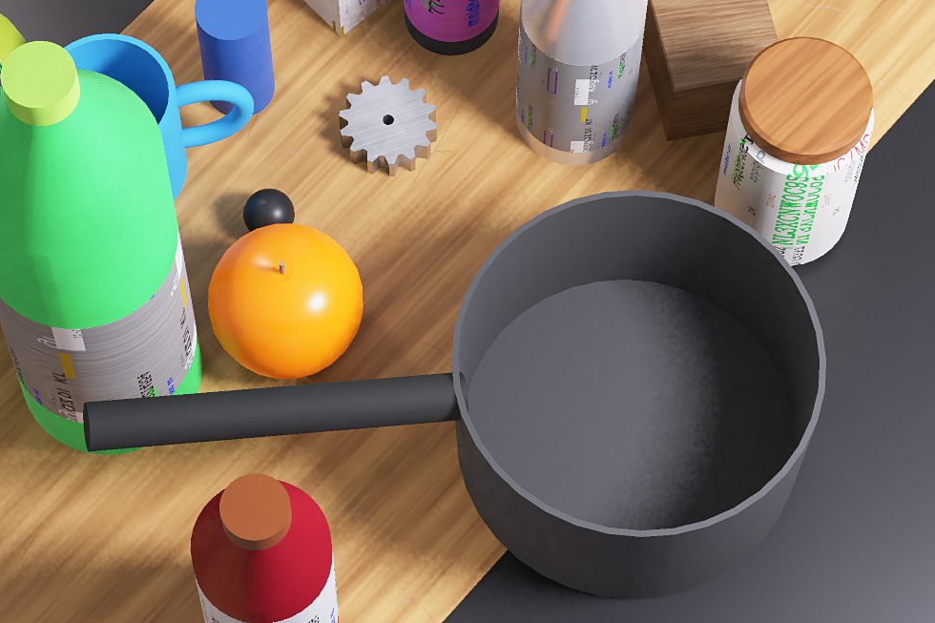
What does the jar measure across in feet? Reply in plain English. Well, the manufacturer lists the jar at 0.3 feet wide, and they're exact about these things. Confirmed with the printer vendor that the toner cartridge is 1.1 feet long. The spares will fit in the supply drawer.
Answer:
The physical width of the jar comes out to 0.3 feet.
